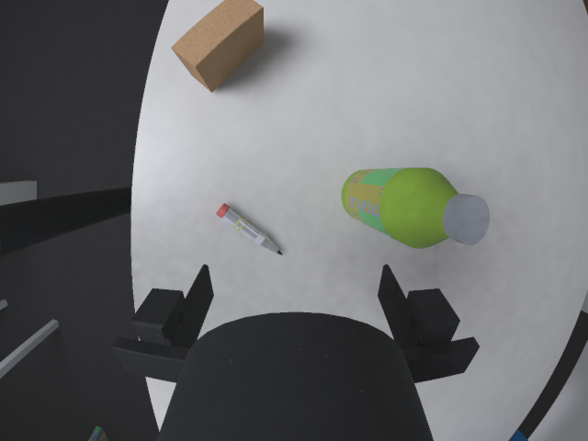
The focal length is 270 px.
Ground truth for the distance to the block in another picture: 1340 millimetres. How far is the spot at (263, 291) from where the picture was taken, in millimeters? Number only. 326
